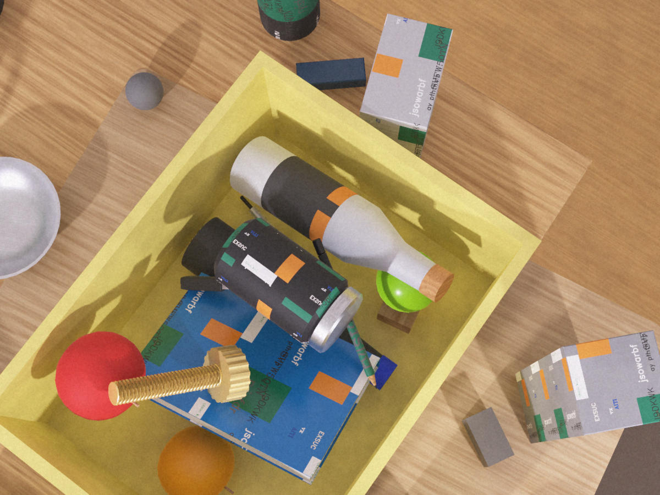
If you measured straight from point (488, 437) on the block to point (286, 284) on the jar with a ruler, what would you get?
0.265 metres
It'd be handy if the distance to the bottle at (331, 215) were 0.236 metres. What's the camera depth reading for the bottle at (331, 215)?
0.858 metres
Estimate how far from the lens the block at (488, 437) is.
0.903 metres
